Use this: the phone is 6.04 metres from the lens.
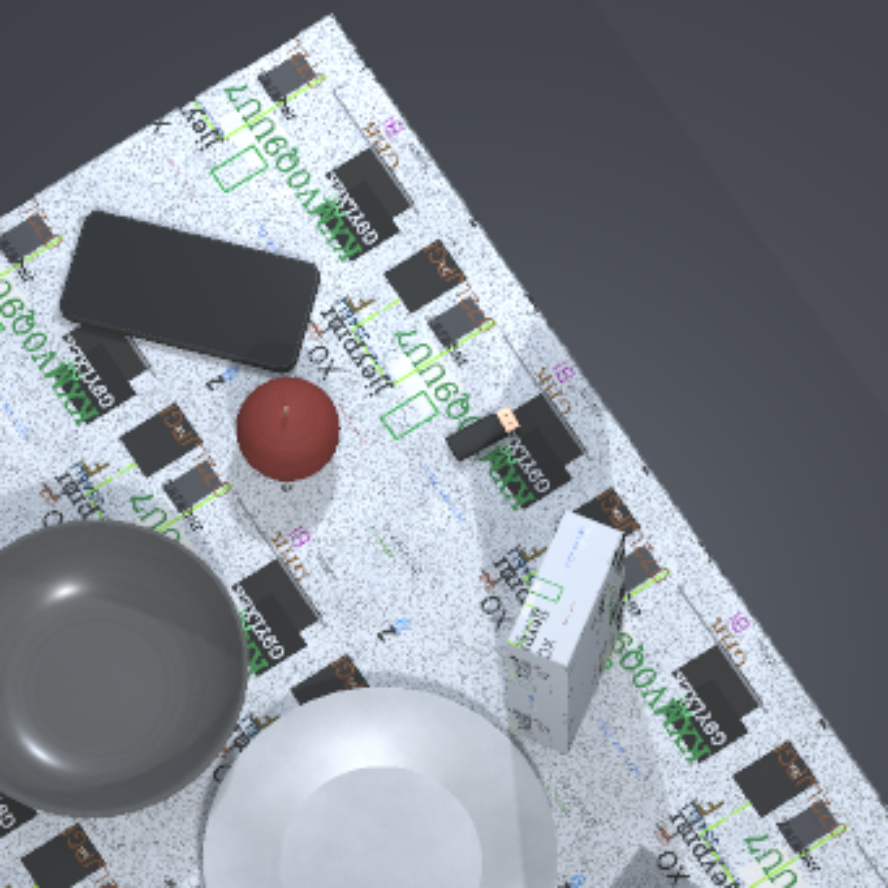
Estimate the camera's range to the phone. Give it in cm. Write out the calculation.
Distance ≈ 604.0 cm (from the question)
Answer: 604.0 cm
